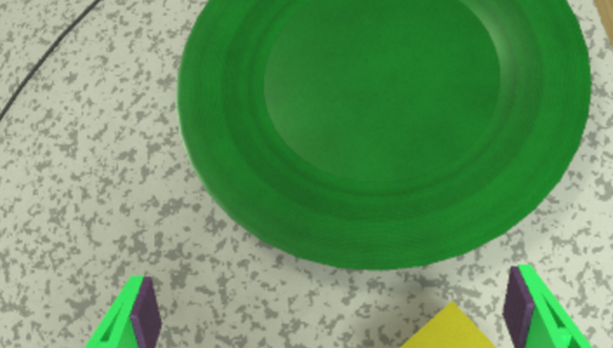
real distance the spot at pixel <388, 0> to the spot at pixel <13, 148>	11 inches
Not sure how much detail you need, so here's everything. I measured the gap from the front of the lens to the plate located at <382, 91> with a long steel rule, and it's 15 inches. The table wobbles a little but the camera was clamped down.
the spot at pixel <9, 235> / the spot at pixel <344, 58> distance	10 inches
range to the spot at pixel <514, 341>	5 inches
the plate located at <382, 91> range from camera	15 inches
